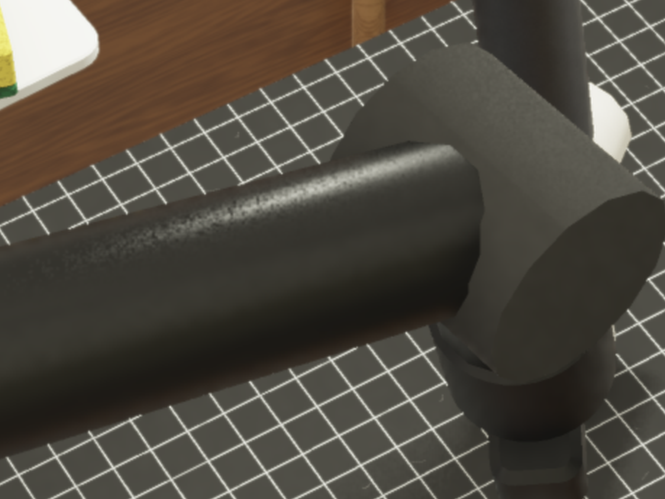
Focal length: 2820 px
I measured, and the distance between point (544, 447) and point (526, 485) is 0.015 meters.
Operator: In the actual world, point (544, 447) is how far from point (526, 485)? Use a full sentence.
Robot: A straight line from point (544, 447) to point (526, 485) would be 0.015 meters long.
